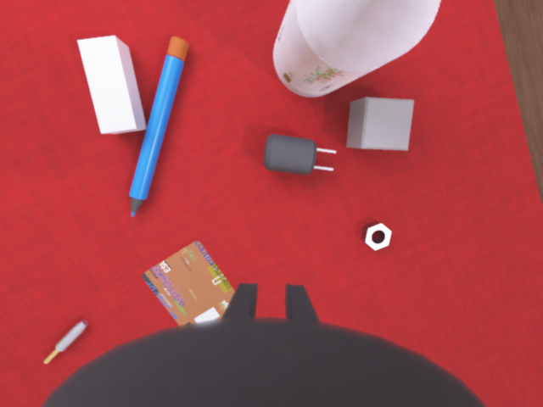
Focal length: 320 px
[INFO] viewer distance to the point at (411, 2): 10.3 cm
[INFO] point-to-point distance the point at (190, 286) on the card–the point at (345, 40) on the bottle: 20.9 cm
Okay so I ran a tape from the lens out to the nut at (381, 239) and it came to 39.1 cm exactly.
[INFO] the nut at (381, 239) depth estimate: 39.1 cm
